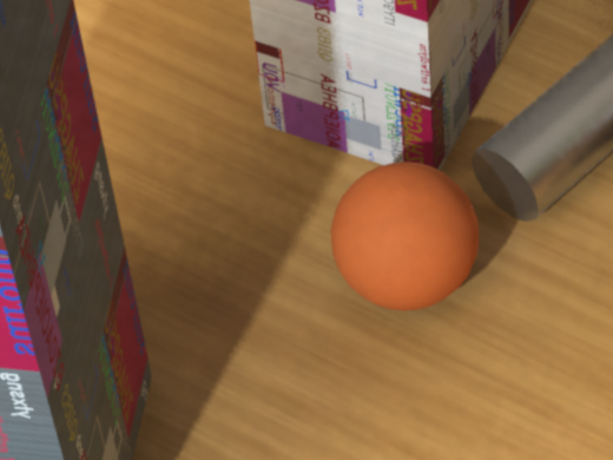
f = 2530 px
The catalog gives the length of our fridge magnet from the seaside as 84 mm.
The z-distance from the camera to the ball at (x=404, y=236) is 708 mm.
